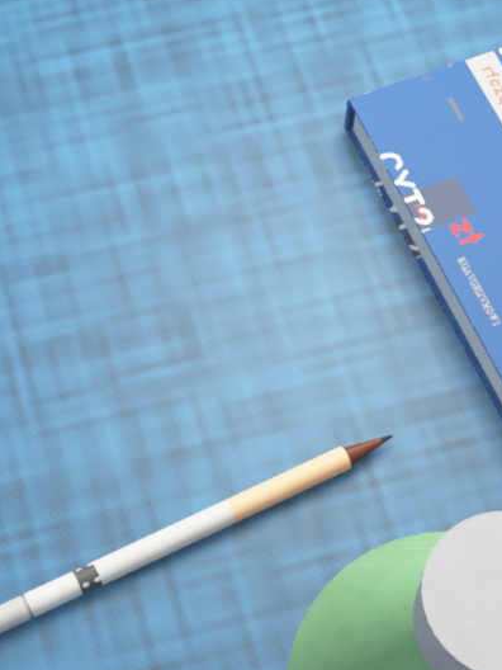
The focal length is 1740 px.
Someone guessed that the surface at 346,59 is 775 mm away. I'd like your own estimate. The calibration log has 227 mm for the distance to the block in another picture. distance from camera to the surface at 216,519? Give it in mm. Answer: about 492 mm
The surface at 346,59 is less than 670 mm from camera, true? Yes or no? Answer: yes
